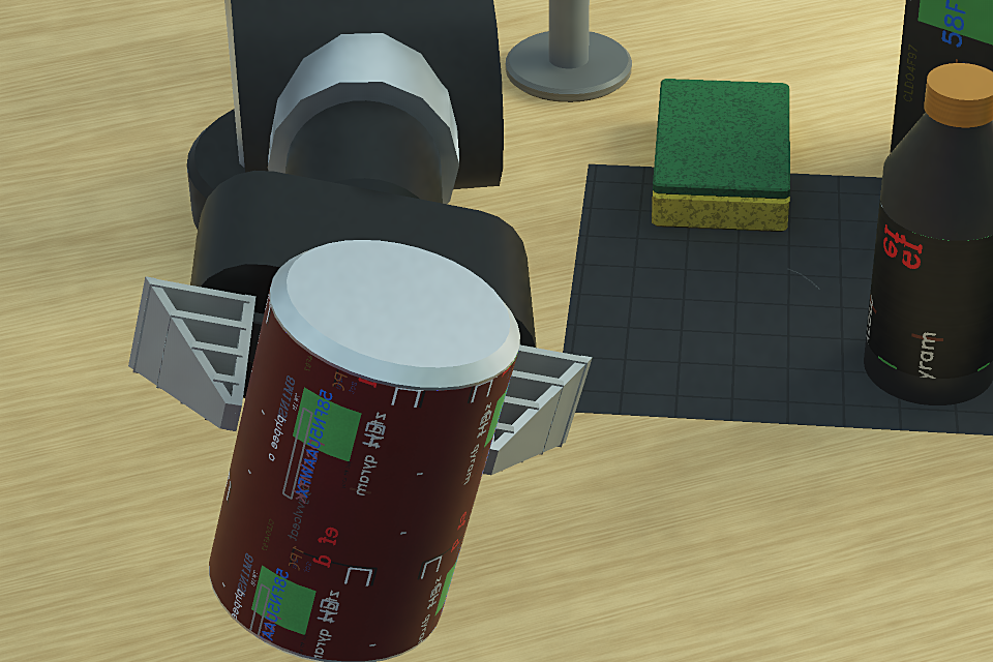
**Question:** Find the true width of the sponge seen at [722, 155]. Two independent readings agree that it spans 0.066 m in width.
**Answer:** 0.066 m

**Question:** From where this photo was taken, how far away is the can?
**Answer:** 0.662 m

